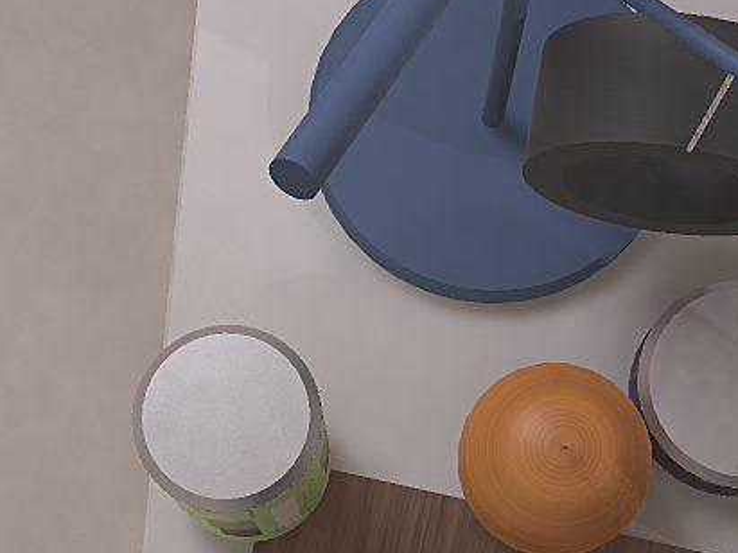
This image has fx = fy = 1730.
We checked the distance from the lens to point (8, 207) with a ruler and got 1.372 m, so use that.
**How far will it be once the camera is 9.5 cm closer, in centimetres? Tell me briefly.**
That would be 127.7 cm.

